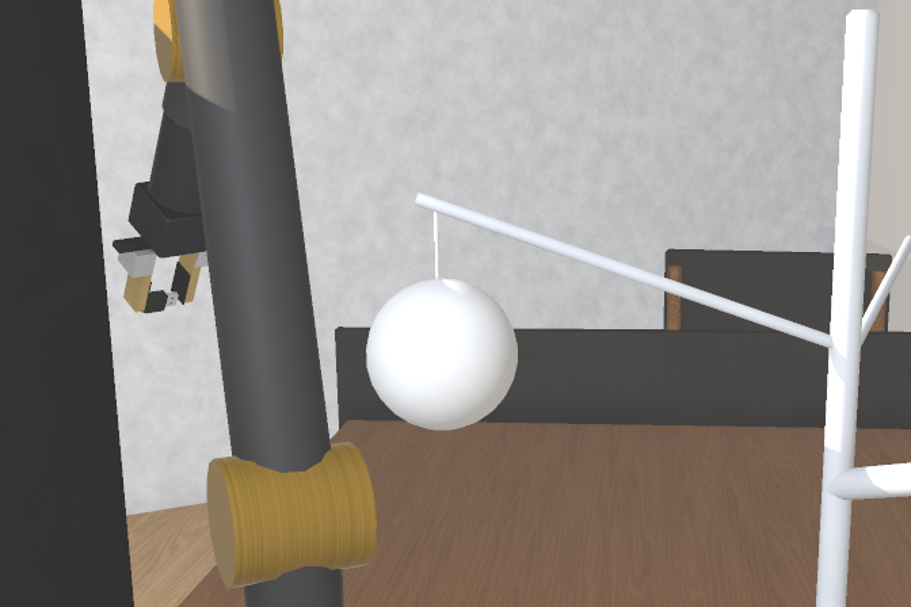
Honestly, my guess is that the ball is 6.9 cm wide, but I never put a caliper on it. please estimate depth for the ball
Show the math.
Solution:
Physical span: about 6.2 cm
Endpoints: (366, 354), (517, 354)
Apparent span = 517 - 366 = 151 px
Focal length: about 1240 px
Distance = focal length * physical span / apparent span = 1240 * 6.2 / 151 = 50.9 cm
